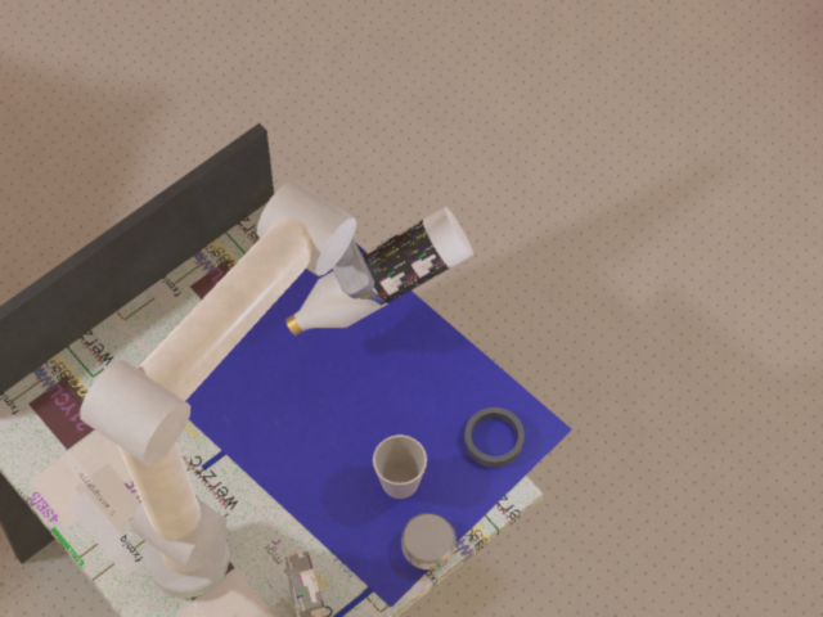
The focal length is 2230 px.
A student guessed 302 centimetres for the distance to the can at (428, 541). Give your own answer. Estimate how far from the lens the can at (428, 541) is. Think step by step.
Actual size ≈ 8.2 cm
Edge pixels: (401, 541), (454, 541)
Size in pixels = 454 - 401 = 53 px
Distance = focal length × actual size / size in pixels = 2230 × 8.2 / 53 = 345.0 cm
